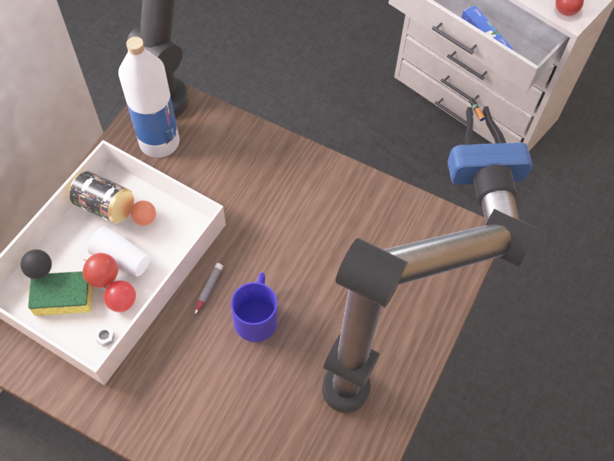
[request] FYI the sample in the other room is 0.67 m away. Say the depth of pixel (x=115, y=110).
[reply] 2.86 m.
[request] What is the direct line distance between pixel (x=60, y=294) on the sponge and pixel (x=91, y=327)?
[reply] 0.09 m.
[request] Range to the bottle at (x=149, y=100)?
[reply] 1.53 m.
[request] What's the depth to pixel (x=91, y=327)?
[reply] 1.51 m.
